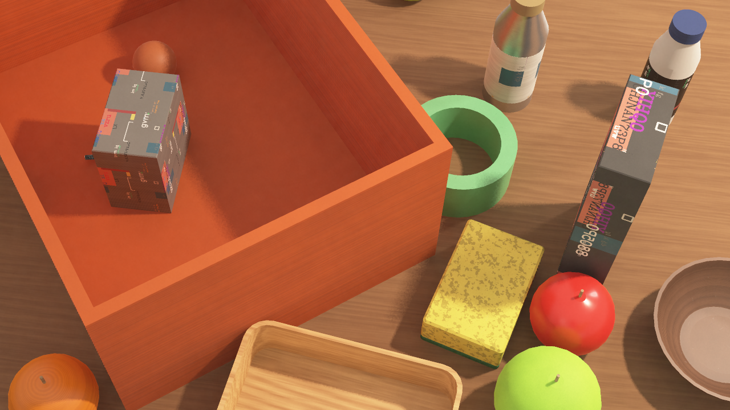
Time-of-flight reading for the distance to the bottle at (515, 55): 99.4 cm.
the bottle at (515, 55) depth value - 99.4 cm
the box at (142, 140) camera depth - 92.1 cm
